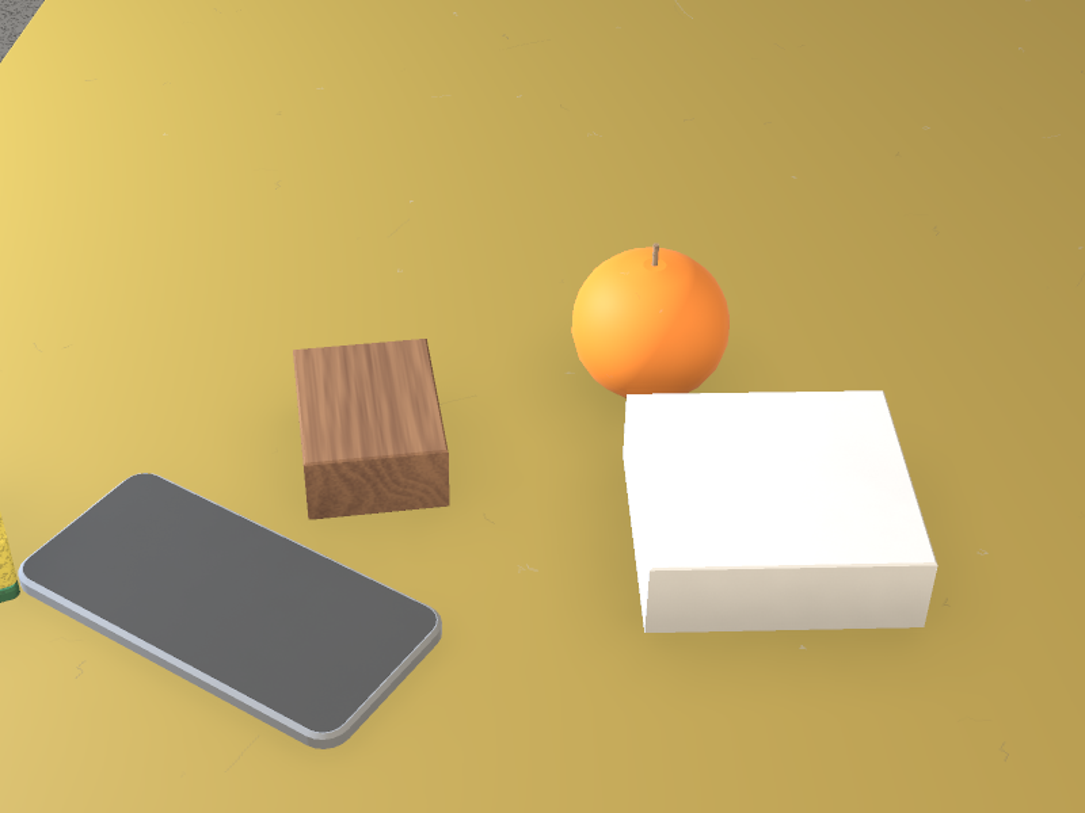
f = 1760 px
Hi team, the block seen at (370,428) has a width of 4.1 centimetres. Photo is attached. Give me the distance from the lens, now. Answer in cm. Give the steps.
Actual span = 4.1 cm (as stated)
Edge pixels: (301, 434), (441, 421)
Span in pixels = √((441 - 301)² + (434 - 421)²) = 141 px
Distance = focal length · actual span / span in pixels = 1760 · 4.1 / 141 = 51.2 cm
